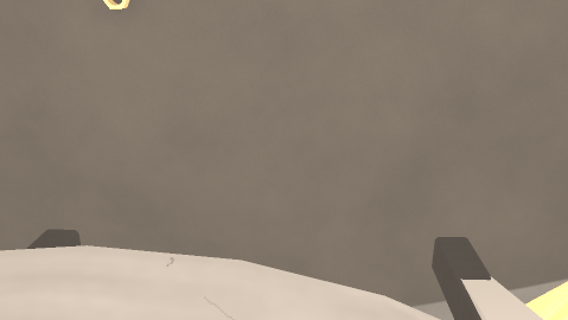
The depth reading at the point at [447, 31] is 20.5 cm.
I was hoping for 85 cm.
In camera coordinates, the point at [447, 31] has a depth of 20.5 cm.
